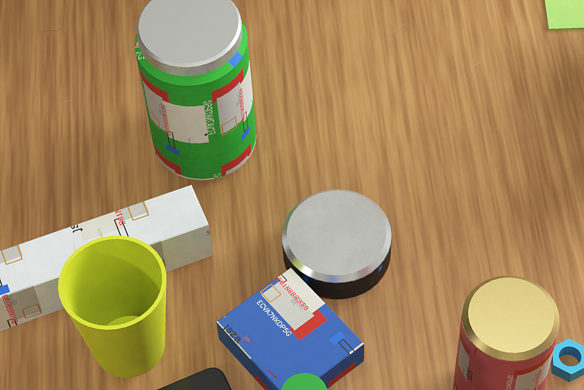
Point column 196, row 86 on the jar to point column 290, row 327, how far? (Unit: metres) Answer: ~0.194 metres
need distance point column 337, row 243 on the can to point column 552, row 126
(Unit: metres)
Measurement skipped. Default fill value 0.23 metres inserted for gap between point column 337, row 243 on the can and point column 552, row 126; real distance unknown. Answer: ~0.227 metres
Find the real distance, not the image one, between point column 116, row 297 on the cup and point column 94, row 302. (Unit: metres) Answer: ~0.02 metres
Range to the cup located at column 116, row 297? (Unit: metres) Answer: ~1.149 metres
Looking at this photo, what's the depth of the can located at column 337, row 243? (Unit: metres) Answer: ~1.162 metres
